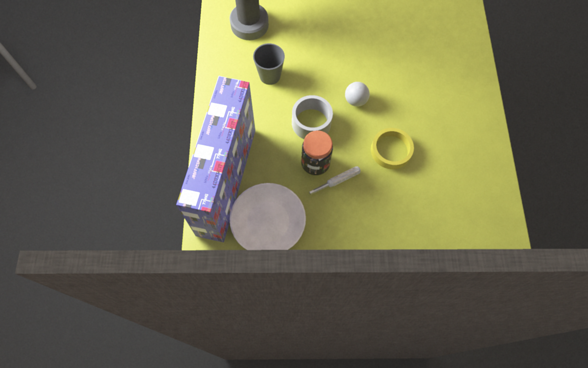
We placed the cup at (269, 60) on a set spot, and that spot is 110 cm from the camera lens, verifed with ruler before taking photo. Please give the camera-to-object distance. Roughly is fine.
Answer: 110 cm.
